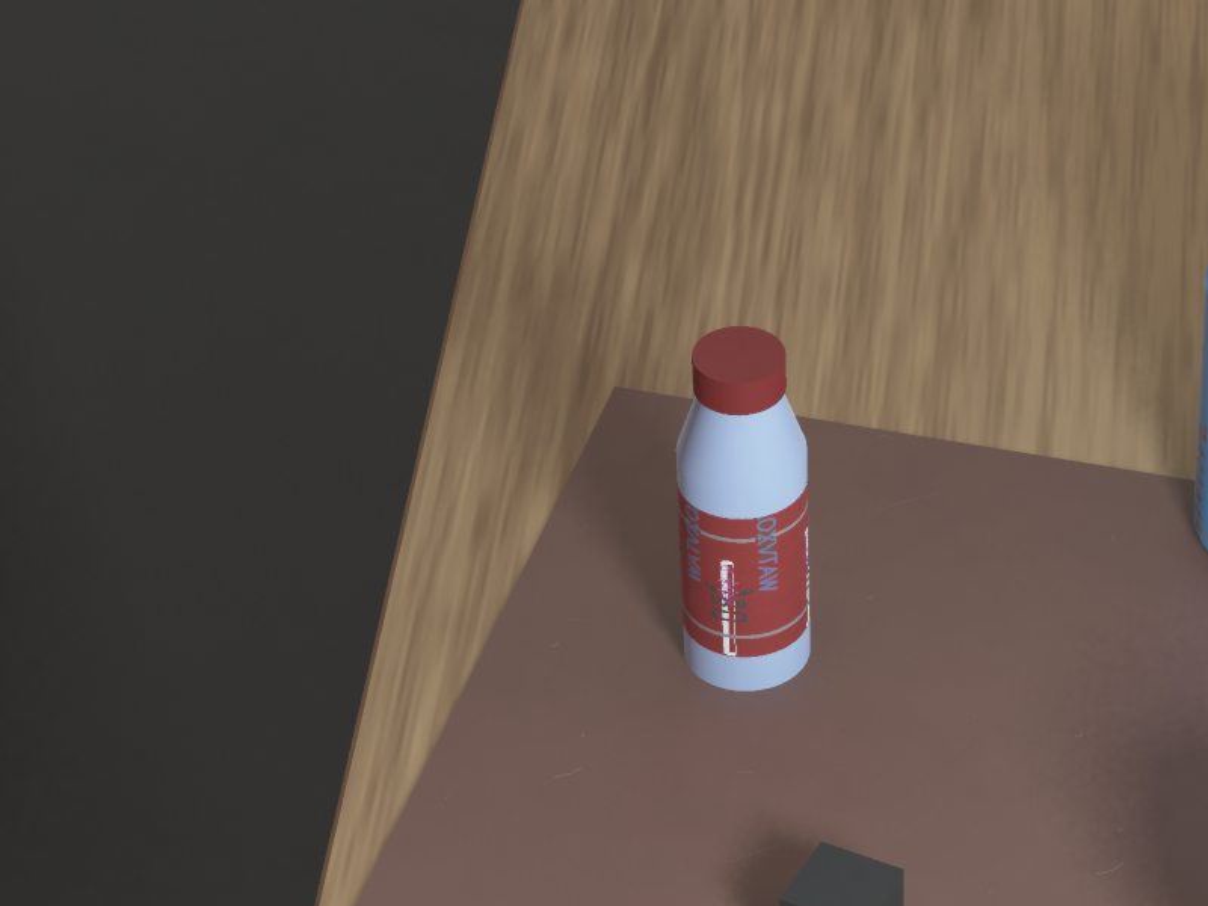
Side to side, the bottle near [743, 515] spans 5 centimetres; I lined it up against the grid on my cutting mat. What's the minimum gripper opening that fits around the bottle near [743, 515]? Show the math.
Real size ≈ 5.0 cm (your figure)
Answer: 5.0 cm
